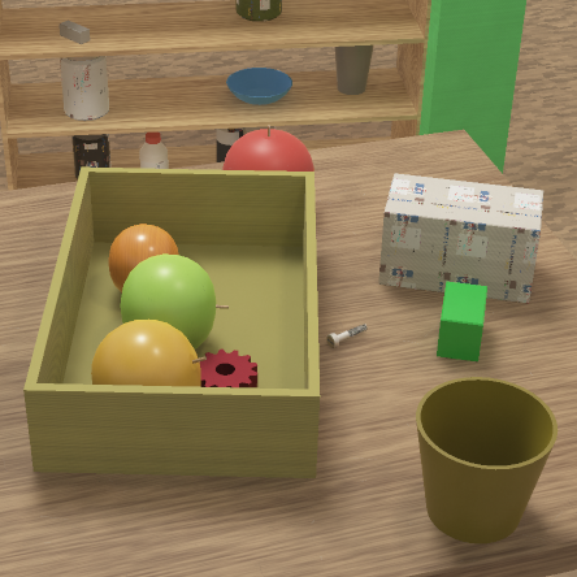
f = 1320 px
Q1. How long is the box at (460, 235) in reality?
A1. Looks like 4.9 inches.

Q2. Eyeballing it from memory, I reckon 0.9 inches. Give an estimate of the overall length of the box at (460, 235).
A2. Around 4.9 inches long.

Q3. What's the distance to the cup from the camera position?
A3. 36.1 inches from the camera.

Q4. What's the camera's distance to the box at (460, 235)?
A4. I'd say 42.6 inches.

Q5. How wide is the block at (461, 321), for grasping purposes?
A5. It's about 1.3 inches across.

